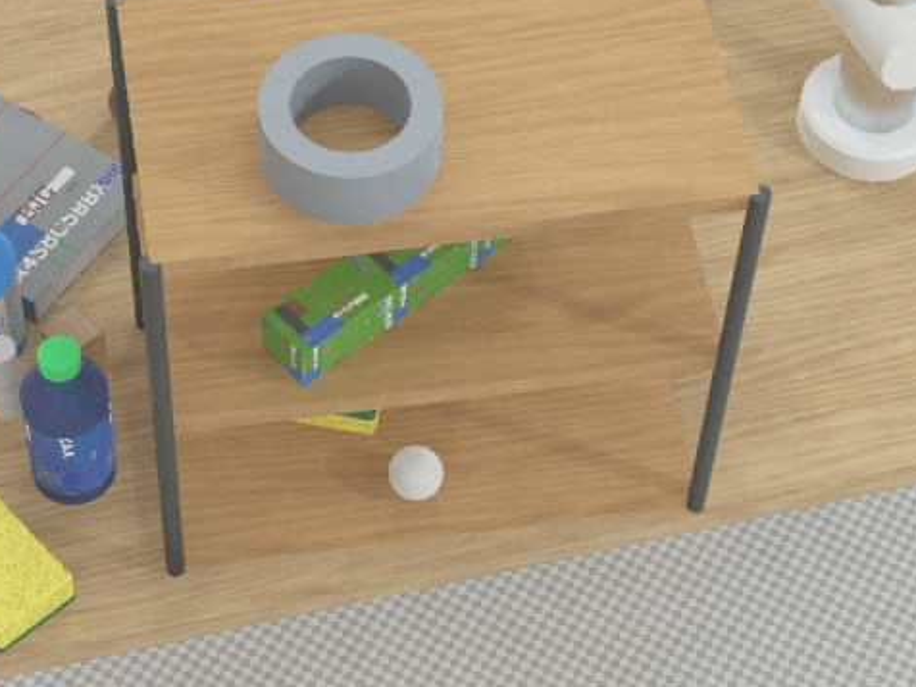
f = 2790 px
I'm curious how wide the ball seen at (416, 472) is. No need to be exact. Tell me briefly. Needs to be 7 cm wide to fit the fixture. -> Around 4 cm, I'd say.
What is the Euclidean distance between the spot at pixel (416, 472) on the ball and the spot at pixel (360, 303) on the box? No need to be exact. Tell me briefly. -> They're about 19 cm apart.
